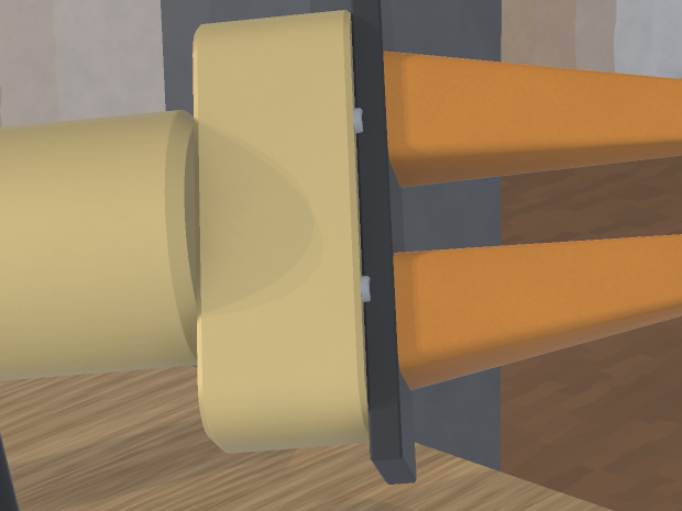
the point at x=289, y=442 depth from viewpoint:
39.1 centimeters
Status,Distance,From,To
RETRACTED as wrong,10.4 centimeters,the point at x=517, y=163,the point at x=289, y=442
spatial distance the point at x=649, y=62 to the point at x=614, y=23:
18 centimeters
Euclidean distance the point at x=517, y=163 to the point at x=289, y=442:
7 centimeters
